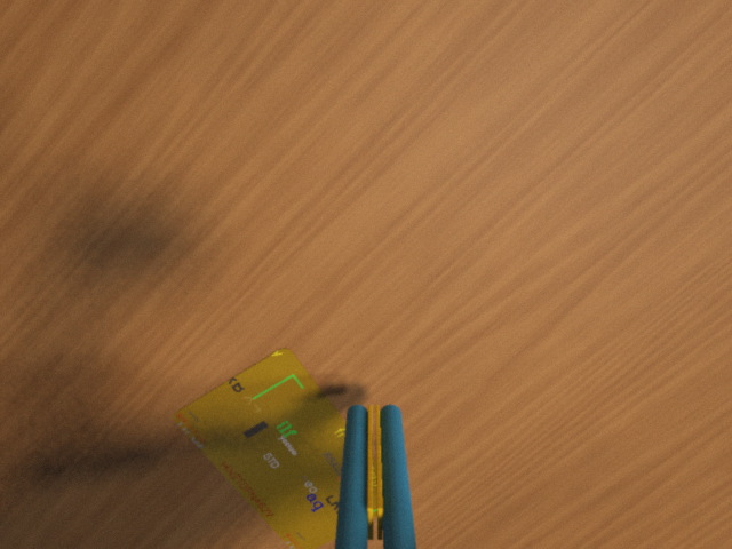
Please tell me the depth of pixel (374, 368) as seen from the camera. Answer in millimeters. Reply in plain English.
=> Looks like 156 mm.
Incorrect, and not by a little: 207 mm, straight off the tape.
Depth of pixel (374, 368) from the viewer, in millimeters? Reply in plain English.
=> From what you told me, 207 mm.
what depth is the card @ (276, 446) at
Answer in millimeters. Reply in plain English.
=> 216 mm from the camera.
